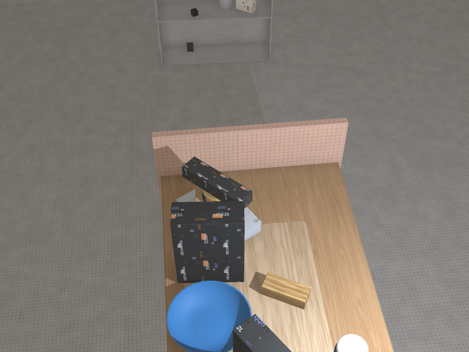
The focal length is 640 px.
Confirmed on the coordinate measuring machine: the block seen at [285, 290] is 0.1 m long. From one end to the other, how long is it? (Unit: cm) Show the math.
Actual span ≈ 10.0 cm (from the question)
So the length is 10.0 cm.
